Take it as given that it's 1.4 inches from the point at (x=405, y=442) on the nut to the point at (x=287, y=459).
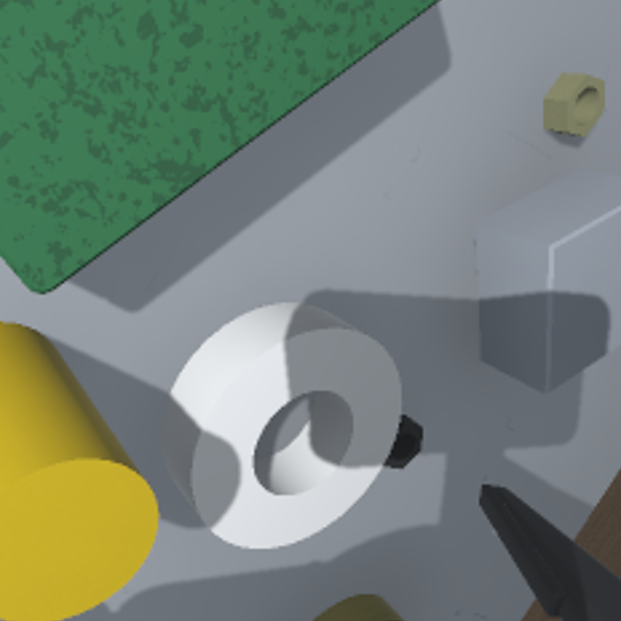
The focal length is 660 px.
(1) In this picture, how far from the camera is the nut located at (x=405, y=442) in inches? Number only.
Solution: 6.4
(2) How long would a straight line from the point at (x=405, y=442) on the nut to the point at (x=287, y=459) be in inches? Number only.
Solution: 1.4
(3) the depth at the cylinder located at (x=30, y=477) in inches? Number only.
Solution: 2.6
